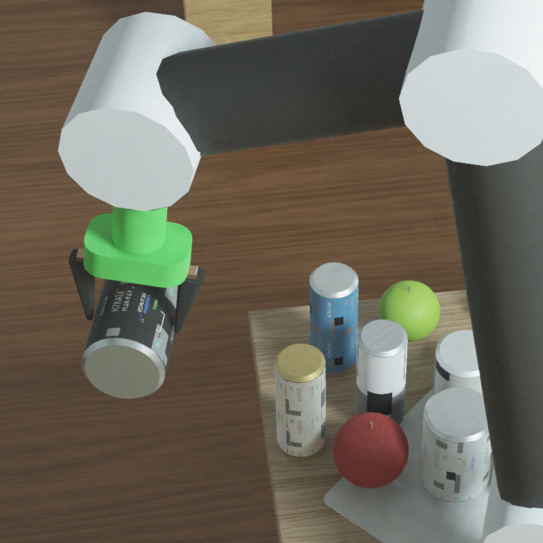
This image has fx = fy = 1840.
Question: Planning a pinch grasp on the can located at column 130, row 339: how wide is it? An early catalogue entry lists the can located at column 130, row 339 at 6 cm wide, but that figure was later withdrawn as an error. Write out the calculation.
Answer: Depth ≈ 161.0 cm
Opposite edges: (91, 327), (172, 347)
Apparent span = √((172 - 91)² + (347 - 327)²) = 83 px
Real span = depth × apparent span / focal length = 161.0 × 83 / 1840 = 7.3 cm
